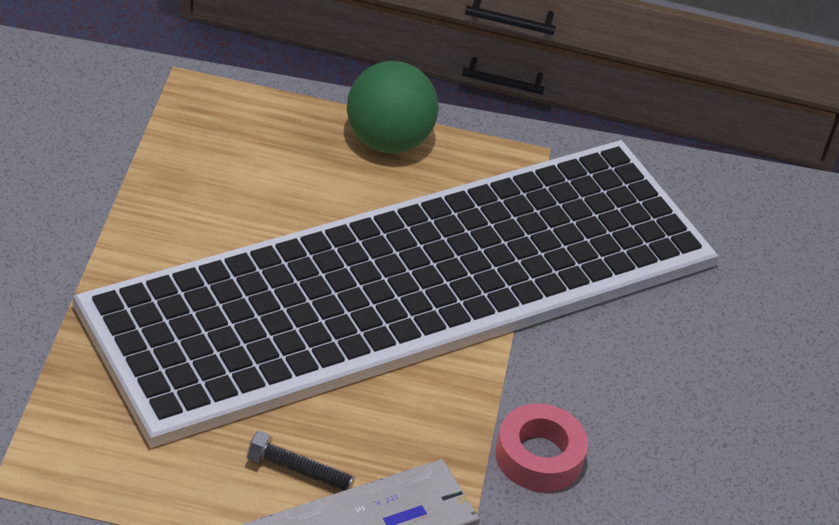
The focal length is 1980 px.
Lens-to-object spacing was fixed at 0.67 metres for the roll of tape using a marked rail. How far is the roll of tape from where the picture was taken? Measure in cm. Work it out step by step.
Distance: about 67.0 cm (your figure)
No estimate is needed, so the answer is 67.0 cm.
